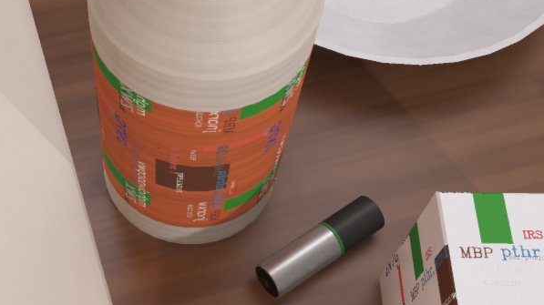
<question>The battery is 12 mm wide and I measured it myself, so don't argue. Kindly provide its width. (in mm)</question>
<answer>12 mm</answer>
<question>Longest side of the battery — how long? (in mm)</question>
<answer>~44 mm</answer>
